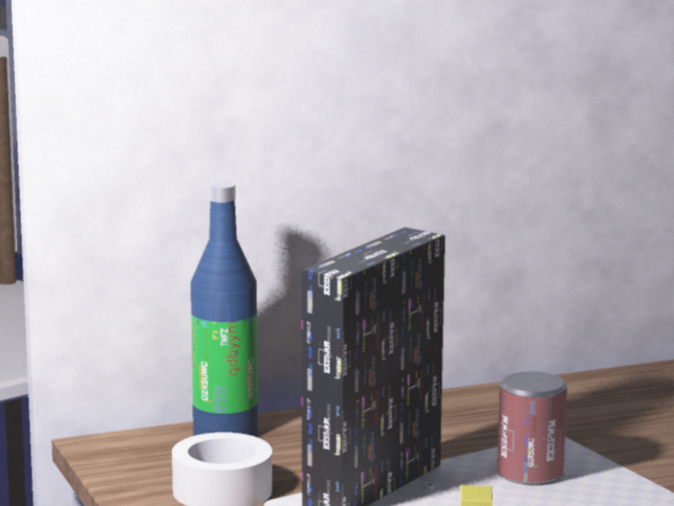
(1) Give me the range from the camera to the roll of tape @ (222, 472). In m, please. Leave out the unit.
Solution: 2.65
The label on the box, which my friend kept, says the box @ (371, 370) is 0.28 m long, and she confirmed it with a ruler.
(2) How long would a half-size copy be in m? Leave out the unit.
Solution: 0.14
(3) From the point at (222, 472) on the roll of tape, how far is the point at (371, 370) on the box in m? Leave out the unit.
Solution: 0.19
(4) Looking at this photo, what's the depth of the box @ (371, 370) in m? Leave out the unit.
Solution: 2.58
